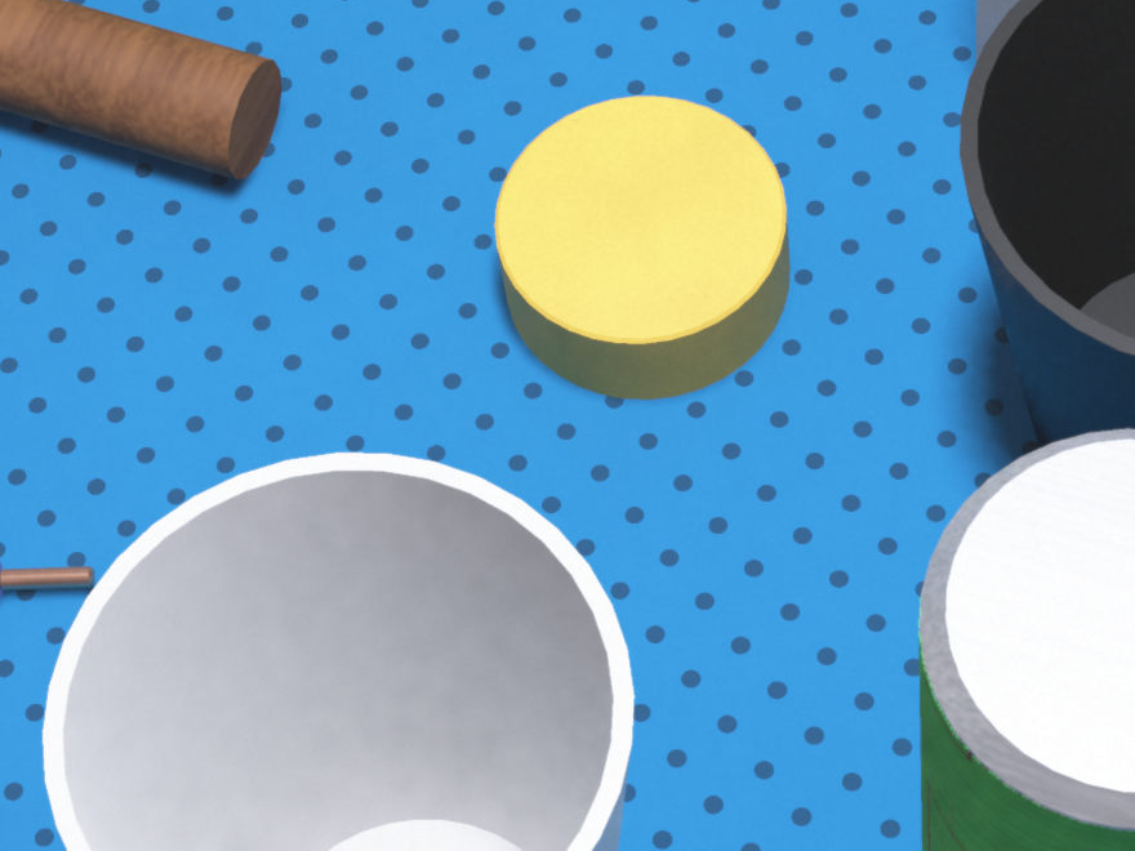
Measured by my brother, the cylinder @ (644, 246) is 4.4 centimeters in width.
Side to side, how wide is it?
4.4 centimeters.
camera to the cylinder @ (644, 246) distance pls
58.8 centimeters.
